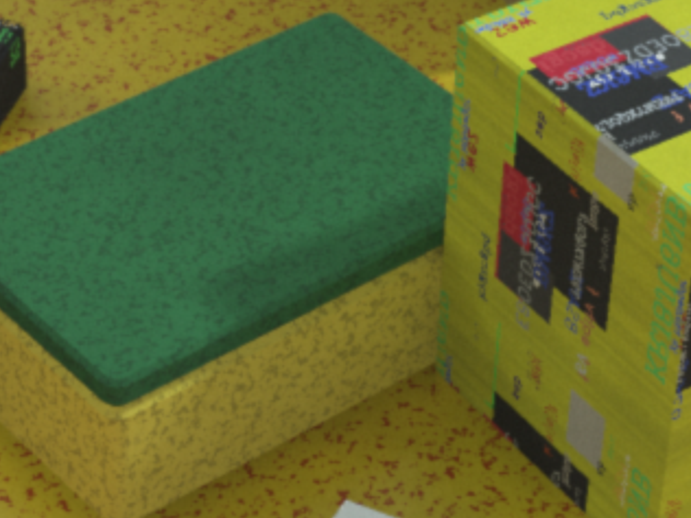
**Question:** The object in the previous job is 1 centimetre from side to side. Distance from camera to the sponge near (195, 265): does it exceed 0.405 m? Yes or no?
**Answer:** yes

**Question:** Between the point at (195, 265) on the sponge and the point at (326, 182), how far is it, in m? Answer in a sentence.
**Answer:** It comes to 0.033 m.

